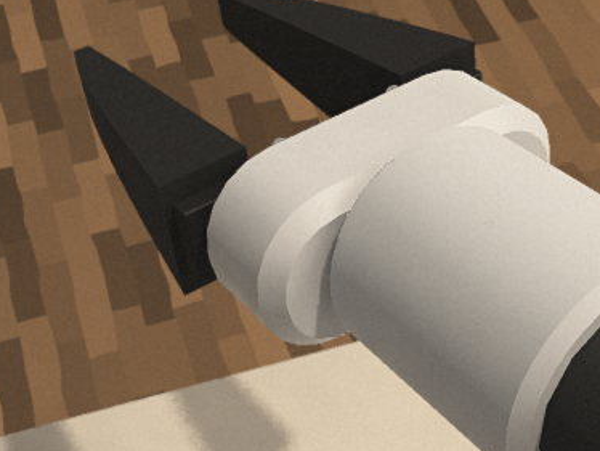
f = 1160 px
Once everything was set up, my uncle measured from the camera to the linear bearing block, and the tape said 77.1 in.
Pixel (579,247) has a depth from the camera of 8.6 in.
